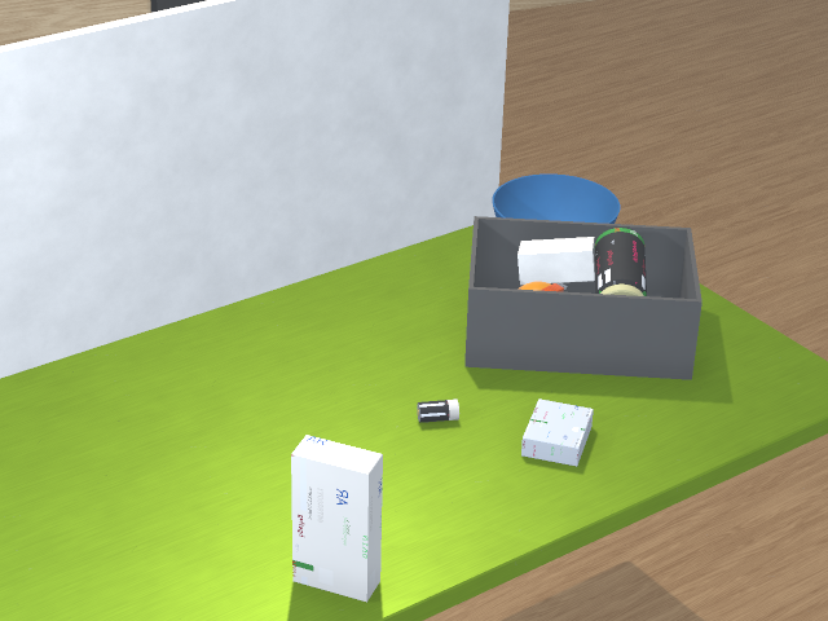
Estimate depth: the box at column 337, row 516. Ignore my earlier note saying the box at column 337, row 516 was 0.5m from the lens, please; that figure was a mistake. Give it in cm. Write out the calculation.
True span ≈ 9.6 cm
Edges: (293, 518), (381, 518)
Span in the image = 381 - 293 = 88 px
Focal length ≈ 1730 px
Distance = focal length · true span / span in the image = 1730 · 9.6 / 88 = 188.7 cm
